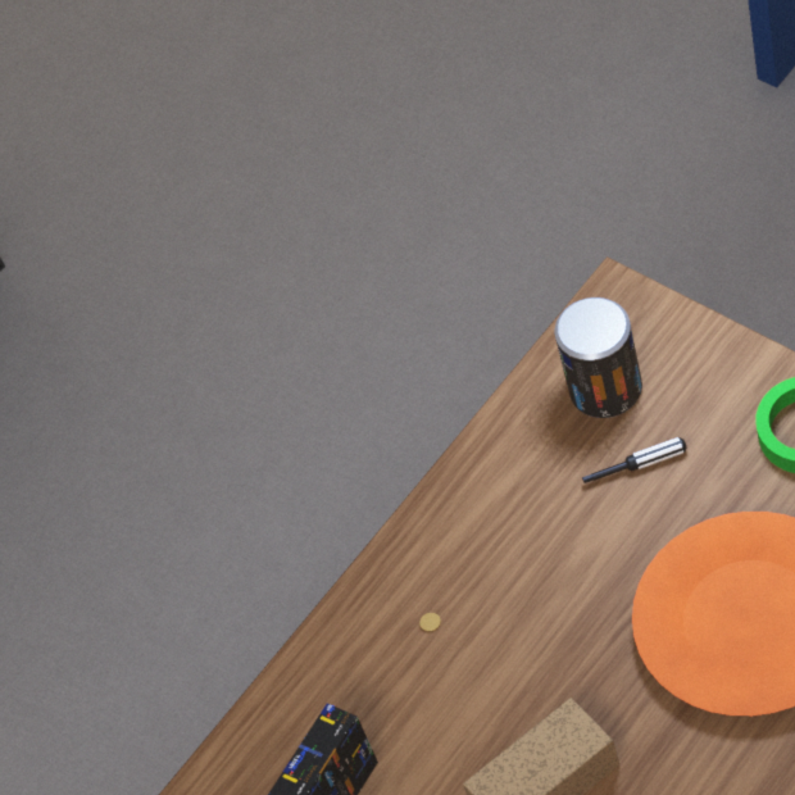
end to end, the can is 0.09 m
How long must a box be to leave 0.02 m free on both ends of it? 0.13 m
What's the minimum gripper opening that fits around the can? 0.05 m
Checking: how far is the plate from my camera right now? 1.85 m
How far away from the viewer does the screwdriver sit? 1.91 m
